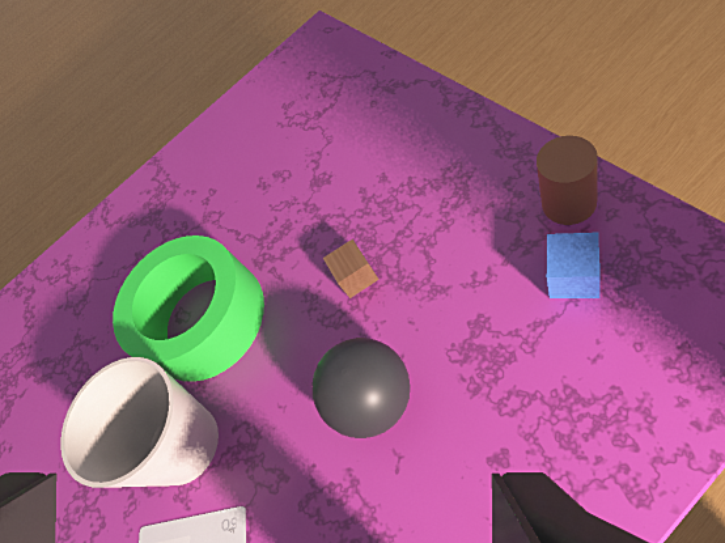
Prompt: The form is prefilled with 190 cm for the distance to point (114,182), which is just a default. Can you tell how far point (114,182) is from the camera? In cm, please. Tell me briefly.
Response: Relative to the camera, point (114,182) sits at a depth of 189 cm.

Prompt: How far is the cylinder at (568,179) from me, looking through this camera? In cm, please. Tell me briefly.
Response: The z-distance from the camera to the cylinder at (568,179) is 39.9 cm.

